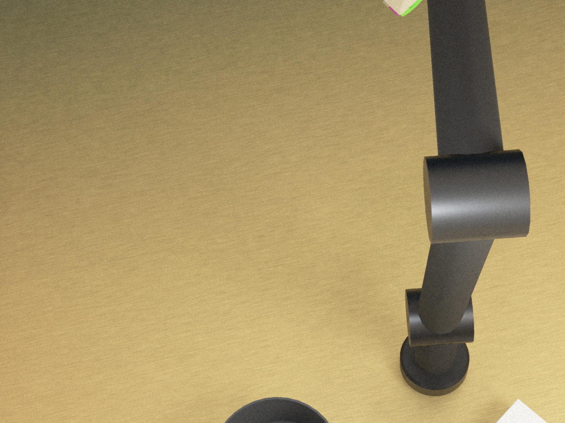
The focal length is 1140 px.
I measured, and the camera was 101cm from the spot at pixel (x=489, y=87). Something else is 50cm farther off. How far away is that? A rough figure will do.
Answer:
151cm
